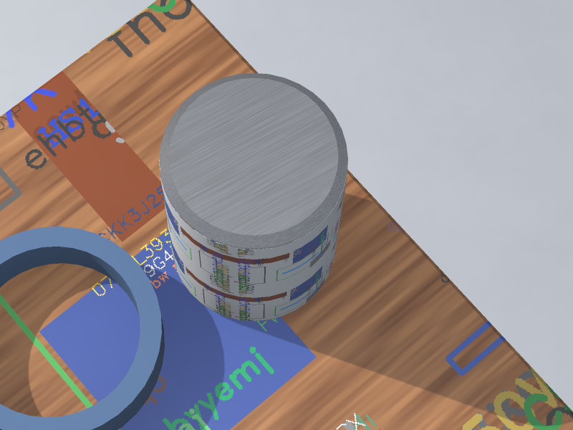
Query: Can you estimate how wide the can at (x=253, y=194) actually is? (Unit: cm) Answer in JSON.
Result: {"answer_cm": 7}
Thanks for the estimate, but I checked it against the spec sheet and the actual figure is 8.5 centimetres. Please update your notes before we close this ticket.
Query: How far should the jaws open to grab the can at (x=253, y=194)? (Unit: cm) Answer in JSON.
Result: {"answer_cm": 8.5}
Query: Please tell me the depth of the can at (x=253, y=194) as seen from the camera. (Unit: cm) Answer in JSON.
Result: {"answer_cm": 74.4}
